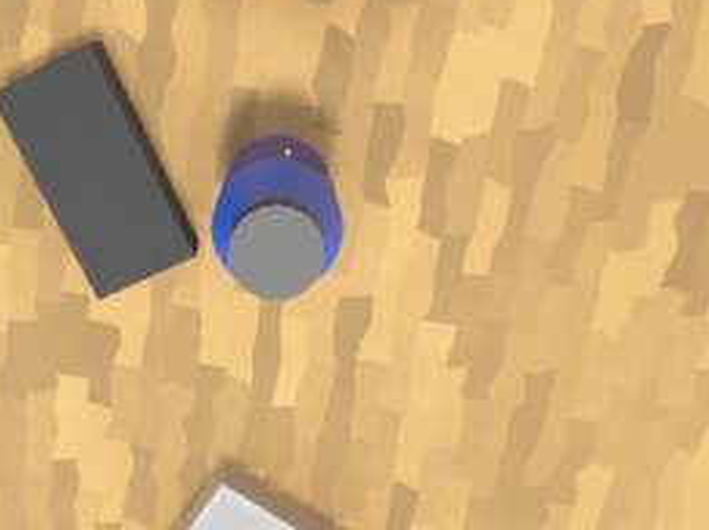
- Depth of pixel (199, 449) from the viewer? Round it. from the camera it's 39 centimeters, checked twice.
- 39 centimeters
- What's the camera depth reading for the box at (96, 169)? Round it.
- 34 centimeters
